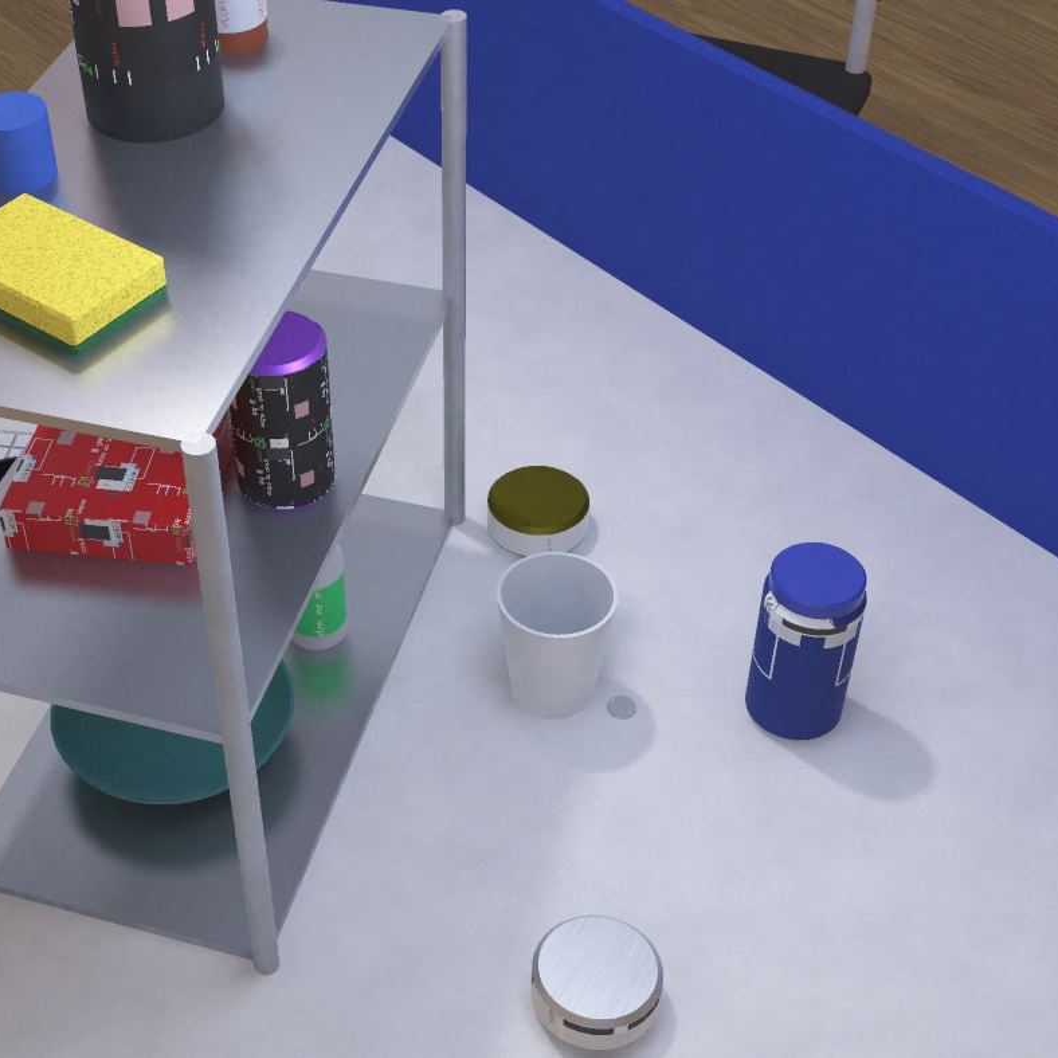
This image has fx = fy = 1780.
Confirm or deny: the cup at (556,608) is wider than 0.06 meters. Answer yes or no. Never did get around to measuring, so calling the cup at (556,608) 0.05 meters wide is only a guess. yes
